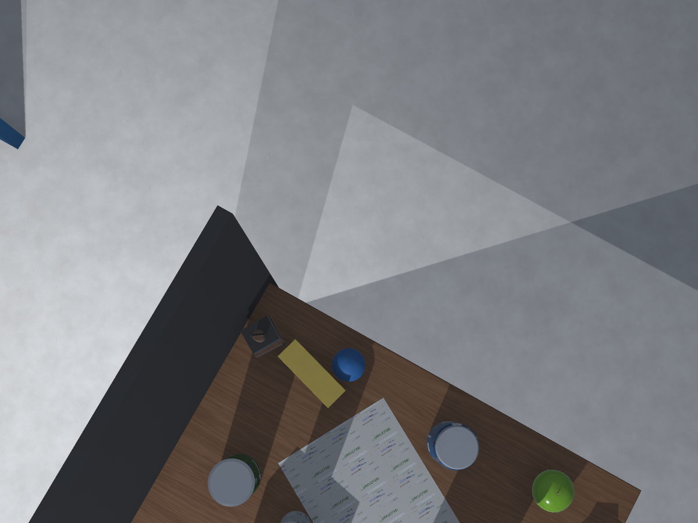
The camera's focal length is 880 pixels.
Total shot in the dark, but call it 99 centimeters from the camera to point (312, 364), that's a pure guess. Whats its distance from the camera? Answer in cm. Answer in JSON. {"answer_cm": 146}
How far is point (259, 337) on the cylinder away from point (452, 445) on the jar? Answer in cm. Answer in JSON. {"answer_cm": 35}
